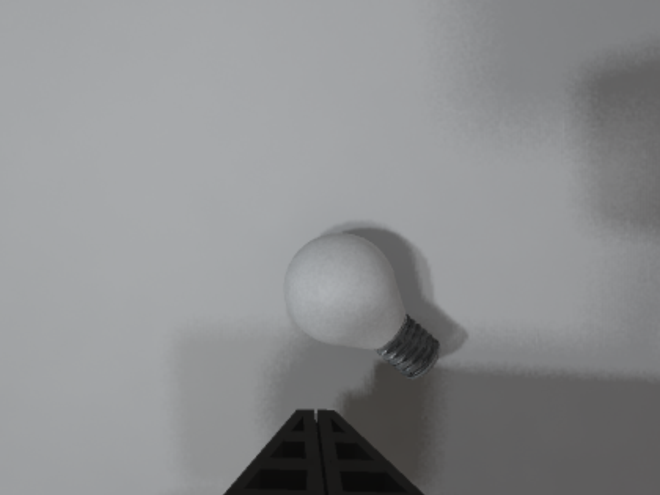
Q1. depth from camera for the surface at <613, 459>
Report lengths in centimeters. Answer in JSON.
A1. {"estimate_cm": 15.8}

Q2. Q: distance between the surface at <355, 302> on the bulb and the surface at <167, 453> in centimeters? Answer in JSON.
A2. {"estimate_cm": 8.1}

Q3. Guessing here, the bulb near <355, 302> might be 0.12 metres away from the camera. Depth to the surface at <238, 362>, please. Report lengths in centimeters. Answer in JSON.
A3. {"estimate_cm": 14.8}

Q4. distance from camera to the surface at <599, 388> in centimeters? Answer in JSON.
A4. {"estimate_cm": 15.2}

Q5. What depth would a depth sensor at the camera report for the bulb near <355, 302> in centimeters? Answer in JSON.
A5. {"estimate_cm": 11.7}

